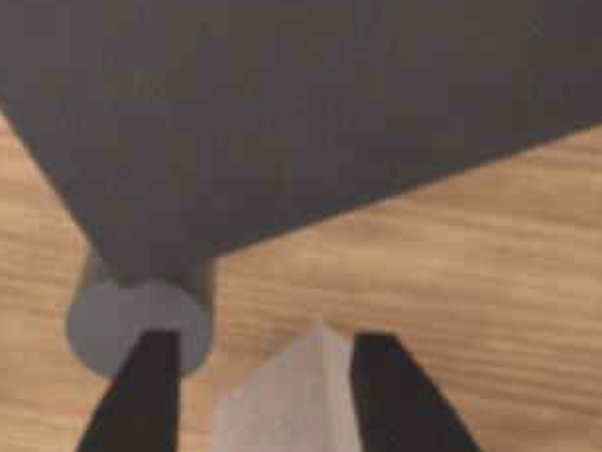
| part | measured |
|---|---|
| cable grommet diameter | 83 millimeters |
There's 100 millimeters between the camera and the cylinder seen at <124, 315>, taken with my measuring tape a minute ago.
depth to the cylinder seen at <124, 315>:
100 millimeters
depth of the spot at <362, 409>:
92 millimeters
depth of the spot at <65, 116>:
72 millimeters
